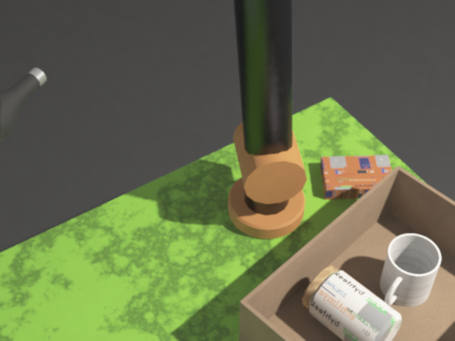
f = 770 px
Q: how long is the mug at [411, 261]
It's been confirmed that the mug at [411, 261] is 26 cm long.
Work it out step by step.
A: Physical span ≈ 26.0 cm (your figure)
There's nothing to calculate: the length is 26.0 cm.
